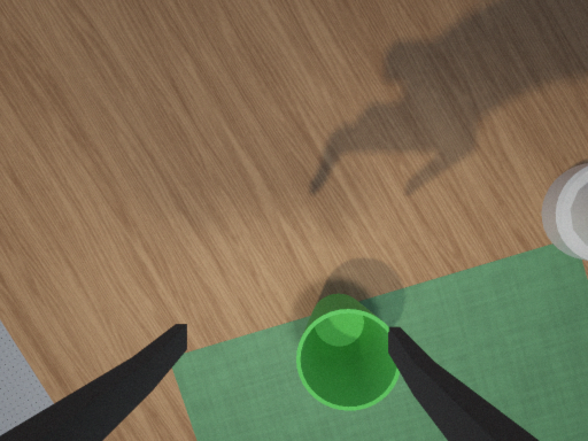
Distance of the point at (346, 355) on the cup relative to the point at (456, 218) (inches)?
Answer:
6.5 inches
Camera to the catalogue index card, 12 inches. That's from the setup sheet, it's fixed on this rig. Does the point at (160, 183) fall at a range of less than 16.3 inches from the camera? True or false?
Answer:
true
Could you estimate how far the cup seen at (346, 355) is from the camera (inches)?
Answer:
11.9 inches
